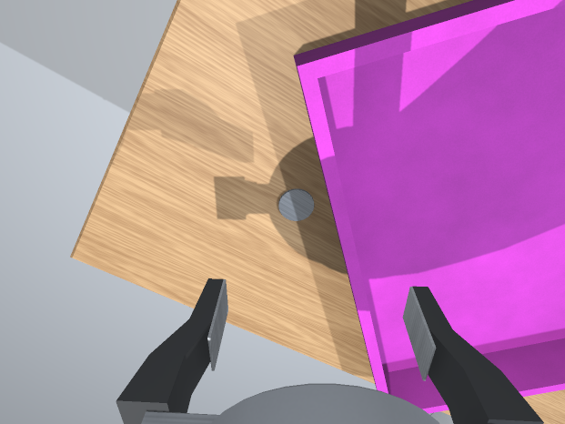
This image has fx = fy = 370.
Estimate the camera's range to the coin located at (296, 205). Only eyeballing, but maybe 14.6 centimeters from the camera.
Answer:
23.5 centimeters
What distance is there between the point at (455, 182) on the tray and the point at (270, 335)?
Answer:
17.7 centimeters
